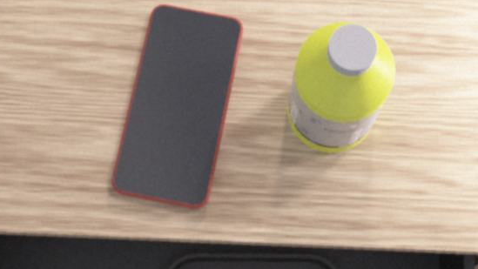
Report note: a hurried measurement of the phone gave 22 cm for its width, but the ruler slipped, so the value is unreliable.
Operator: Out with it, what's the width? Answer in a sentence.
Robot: Measured across, the phone comes to 7.2 cm.
